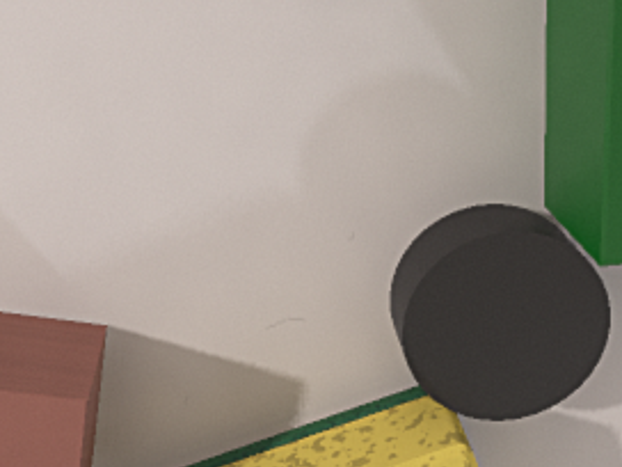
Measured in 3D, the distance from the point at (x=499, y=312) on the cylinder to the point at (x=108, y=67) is 11.2 centimetres.
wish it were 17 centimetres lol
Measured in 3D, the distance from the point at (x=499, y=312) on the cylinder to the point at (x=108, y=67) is 11.2 centimetres.
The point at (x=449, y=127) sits 27 centimetres from the camera.
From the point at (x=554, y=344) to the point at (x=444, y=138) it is 5.7 centimetres.
